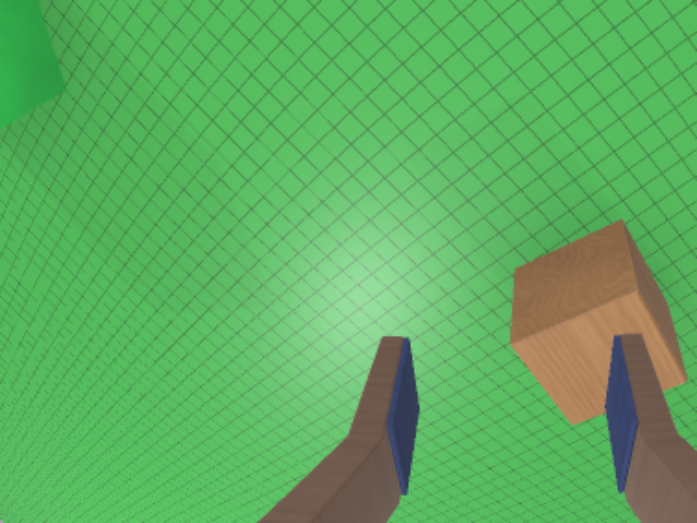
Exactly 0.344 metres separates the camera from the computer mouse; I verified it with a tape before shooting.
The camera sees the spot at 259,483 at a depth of 0.345 metres.
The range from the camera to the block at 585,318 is 0.171 metres.
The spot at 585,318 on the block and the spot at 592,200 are 0.047 metres apart.
